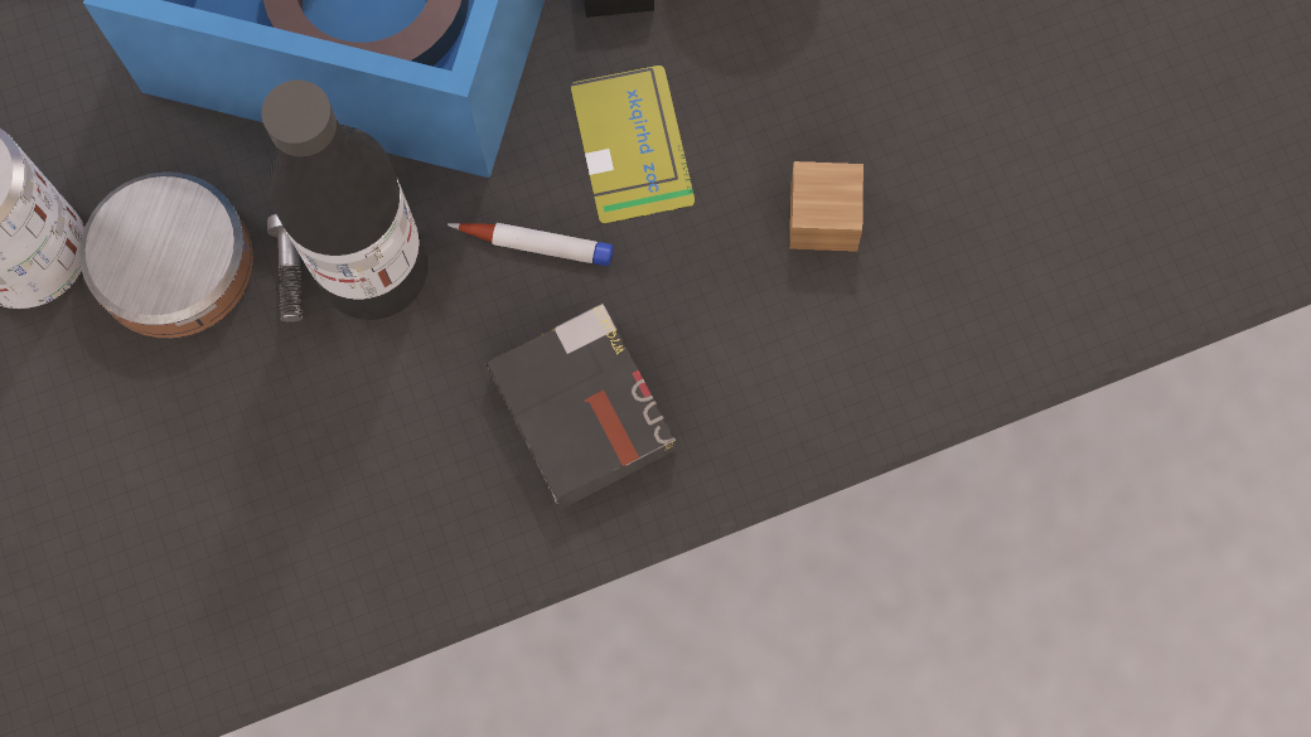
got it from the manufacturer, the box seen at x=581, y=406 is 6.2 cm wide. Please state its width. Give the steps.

Physical span ≈ 6.2 cm (from the question)
Answer: 6.2 cm
